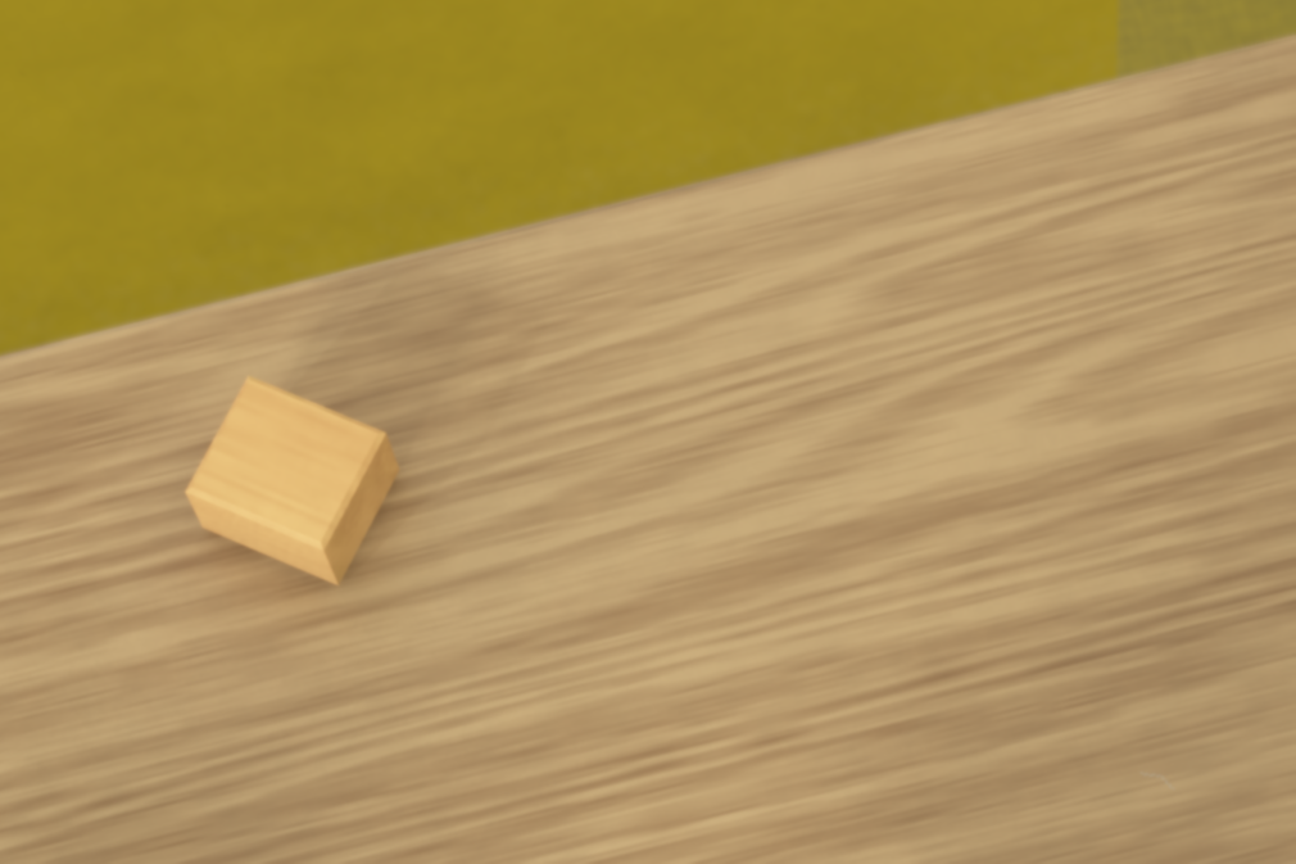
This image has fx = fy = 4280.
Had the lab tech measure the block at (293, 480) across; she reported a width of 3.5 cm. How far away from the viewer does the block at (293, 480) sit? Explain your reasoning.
Real span ≈ 3.5 cm (from the question)
Edge pixels: (211, 444), (375, 514)
Span in pixels = √((375 − 211)² + (514 − 444)²) = 178 px
Depth = focal length × real span ÷ span in pixels = 4280 × 3.5 ÷ 178 = 84.2 cm
